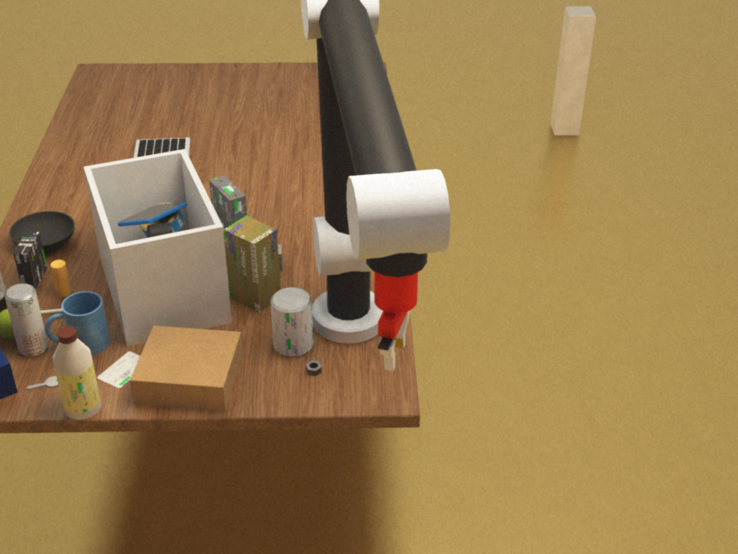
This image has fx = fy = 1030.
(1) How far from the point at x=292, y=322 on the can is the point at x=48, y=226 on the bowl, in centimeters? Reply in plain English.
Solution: Roughly 69 centimeters in a straight line.
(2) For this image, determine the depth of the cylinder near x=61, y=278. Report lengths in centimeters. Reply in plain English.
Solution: I'd say 200 centimeters.
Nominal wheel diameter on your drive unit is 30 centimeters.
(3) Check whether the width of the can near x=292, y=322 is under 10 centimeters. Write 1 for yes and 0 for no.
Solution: 1
